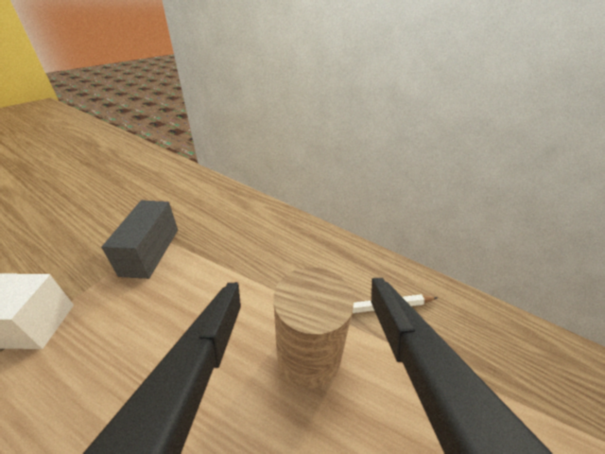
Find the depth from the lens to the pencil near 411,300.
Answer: 25.4cm
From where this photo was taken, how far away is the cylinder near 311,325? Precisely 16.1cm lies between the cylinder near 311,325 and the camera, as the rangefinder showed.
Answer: 16.1cm
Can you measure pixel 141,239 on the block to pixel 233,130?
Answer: 73.1cm
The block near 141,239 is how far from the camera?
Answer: 25.5cm
